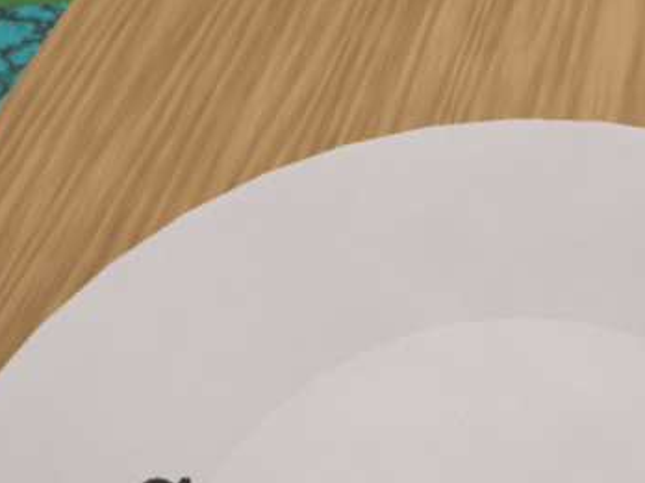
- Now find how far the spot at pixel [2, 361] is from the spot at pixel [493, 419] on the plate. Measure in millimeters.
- Straight line: 129 mm.
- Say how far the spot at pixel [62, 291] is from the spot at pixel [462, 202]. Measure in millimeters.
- My estimate is 111 mm.
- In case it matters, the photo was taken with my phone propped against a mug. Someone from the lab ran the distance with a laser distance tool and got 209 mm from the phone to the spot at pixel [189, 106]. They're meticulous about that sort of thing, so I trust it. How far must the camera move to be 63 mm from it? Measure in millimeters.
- Going by the figure you gave, it's 146 mm.
